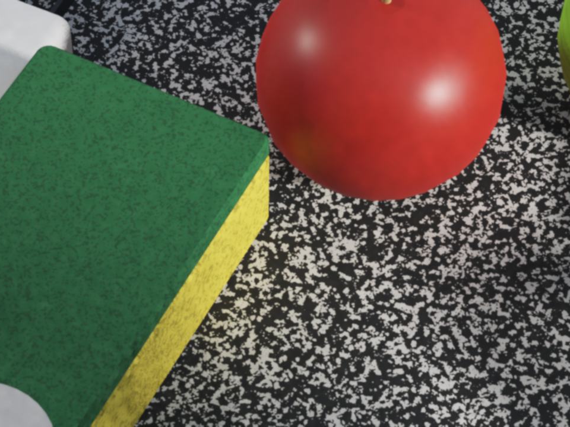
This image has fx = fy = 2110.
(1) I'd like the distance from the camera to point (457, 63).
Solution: 534 mm
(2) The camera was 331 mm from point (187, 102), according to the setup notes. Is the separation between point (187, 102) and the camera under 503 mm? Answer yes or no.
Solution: yes
